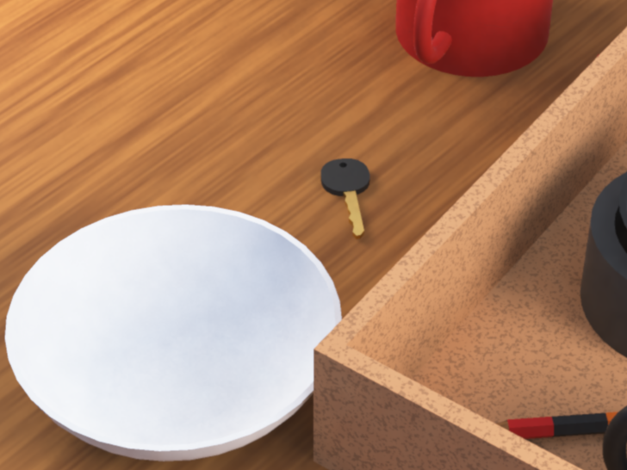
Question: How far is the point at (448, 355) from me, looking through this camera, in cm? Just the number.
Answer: 84.6

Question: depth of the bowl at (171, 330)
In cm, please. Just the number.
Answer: 85.5

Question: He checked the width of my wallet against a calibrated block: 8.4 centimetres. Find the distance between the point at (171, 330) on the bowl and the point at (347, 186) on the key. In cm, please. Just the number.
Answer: 13.5

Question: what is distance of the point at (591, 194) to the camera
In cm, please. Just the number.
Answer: 92.6

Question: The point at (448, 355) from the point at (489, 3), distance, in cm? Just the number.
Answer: 22.1

